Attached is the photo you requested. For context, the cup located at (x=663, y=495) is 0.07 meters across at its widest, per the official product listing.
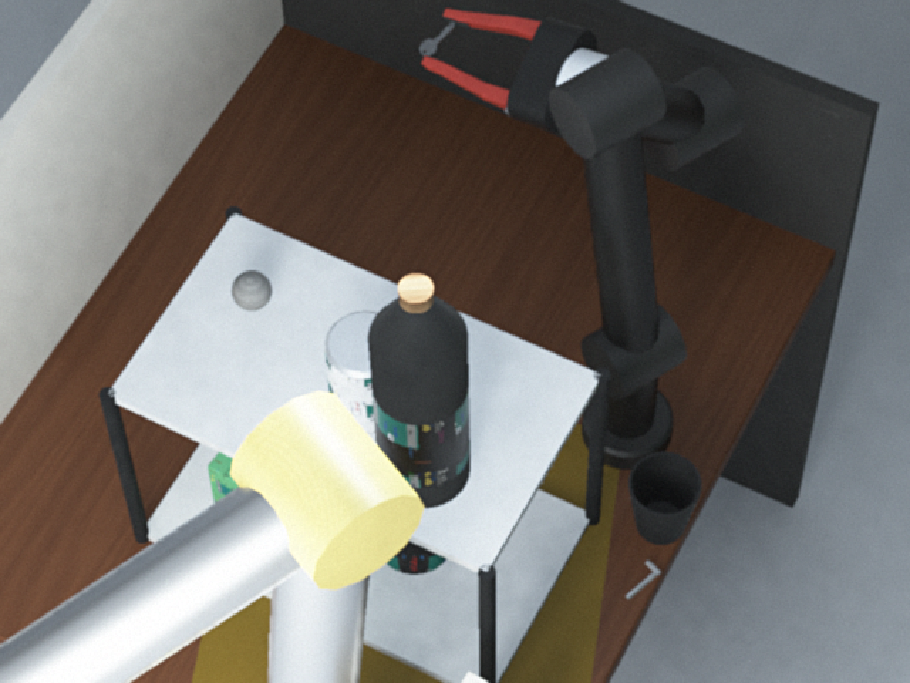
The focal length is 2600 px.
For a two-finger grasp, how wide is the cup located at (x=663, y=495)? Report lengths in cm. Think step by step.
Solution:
True size = 7.0 cm (as stated)
Answer: 7.0 cm
